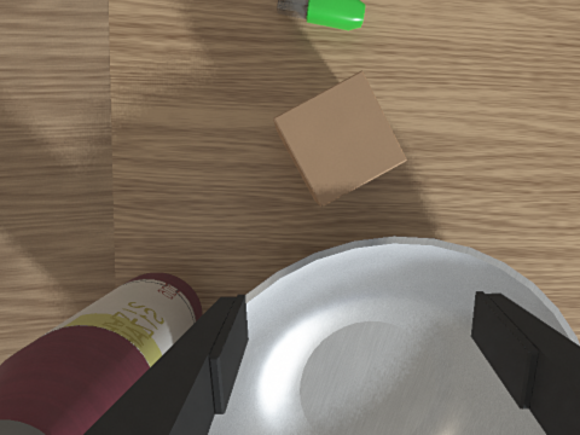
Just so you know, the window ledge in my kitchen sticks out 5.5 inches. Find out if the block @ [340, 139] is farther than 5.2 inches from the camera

Yes.

